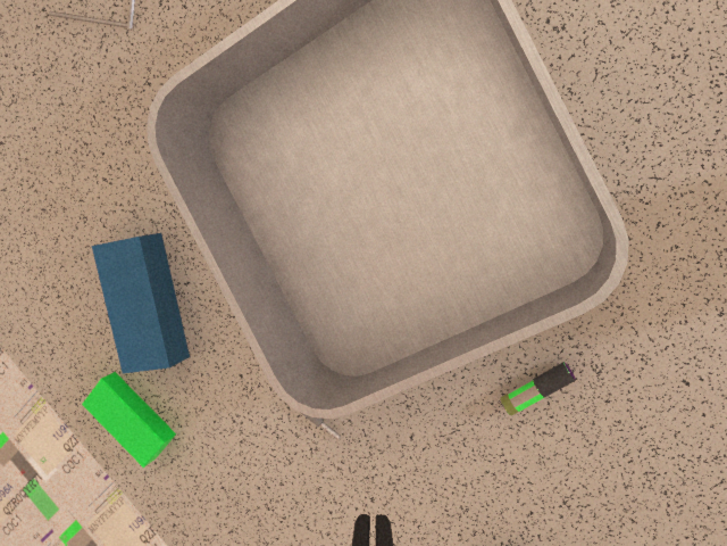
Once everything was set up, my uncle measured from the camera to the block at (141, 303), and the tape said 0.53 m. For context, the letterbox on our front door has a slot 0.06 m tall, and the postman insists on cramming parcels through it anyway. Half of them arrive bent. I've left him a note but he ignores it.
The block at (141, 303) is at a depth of 0.53 m.
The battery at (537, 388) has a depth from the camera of 0.46 m.
